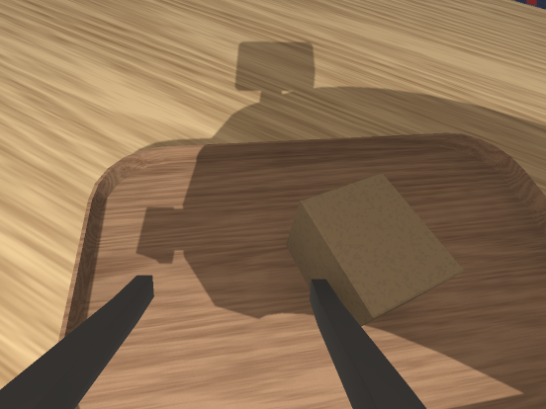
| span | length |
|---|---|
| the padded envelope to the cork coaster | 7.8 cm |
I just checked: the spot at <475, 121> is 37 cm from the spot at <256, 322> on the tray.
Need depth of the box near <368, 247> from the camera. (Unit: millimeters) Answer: 175 mm
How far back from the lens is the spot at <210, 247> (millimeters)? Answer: 237 mm
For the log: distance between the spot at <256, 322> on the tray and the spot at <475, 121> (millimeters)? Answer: 370 mm
